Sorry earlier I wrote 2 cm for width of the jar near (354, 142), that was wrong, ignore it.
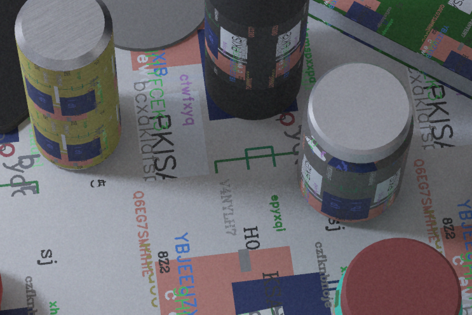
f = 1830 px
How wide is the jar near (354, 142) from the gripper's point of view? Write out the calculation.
Depth ~ 103.4 cm
Edge pixels: (300, 134), (408, 149)
Span in pixels = sqrt((408 - 300)**2 + (149 - 134)**2) = 109 px
Physical span = depth * span in pixels / focal length = 103.4 * 109 / 1830 = 6.2 cm
